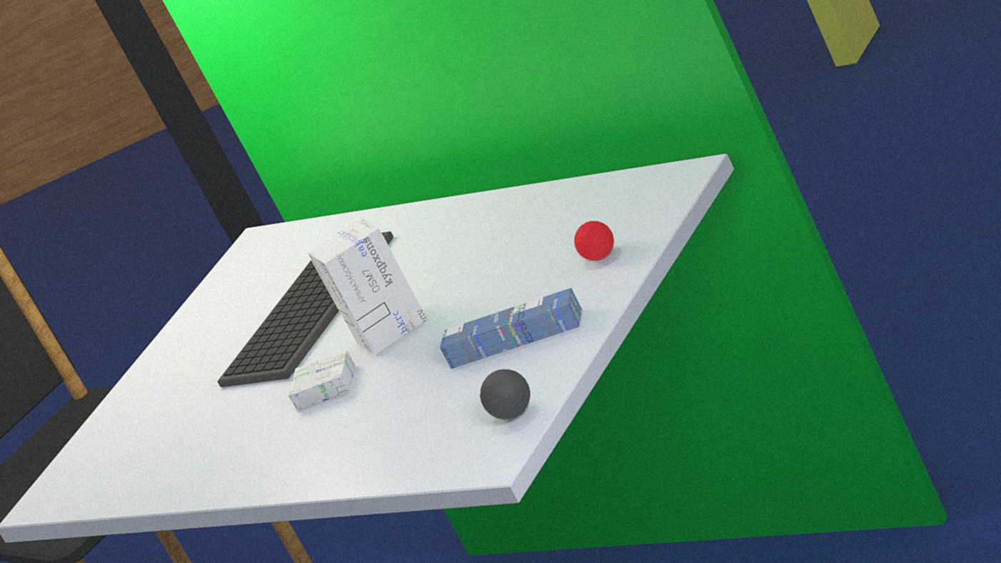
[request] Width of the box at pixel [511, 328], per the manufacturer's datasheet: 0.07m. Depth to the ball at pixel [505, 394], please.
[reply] That's 4.89m.
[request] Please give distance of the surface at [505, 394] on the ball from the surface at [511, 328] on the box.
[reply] 0.27m
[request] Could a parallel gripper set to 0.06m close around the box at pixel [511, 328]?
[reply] no
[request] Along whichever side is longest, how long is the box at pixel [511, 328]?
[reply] 0.27m.
